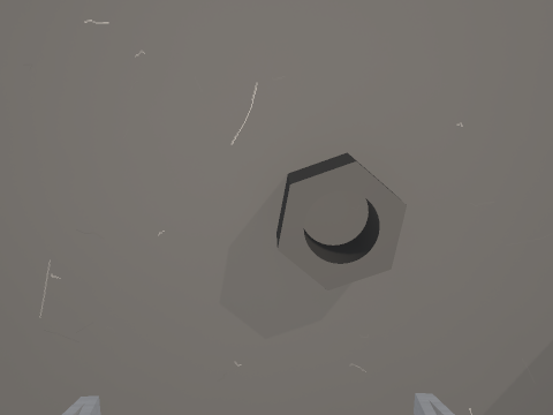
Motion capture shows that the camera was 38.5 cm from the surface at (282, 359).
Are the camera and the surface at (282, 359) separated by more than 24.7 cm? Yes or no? Yes.
